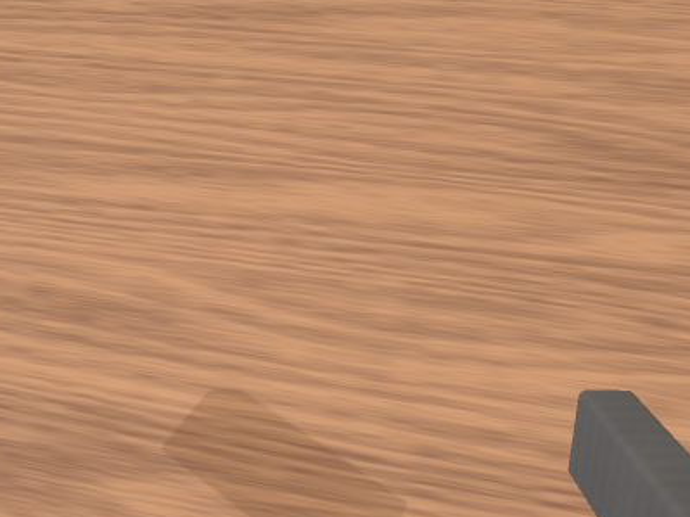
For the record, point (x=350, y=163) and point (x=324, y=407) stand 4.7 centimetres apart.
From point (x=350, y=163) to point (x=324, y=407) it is 4.7 centimetres.
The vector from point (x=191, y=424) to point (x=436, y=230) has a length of 5.4 centimetres.
